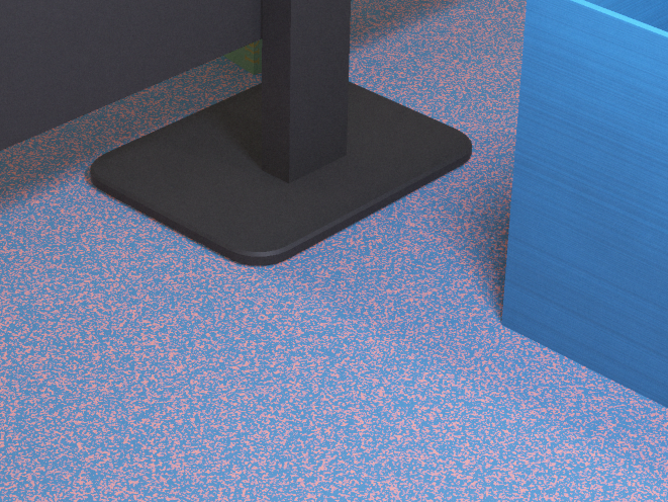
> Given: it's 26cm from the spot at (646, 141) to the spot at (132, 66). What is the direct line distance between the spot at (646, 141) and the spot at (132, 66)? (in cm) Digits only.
26
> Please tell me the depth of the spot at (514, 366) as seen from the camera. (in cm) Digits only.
93
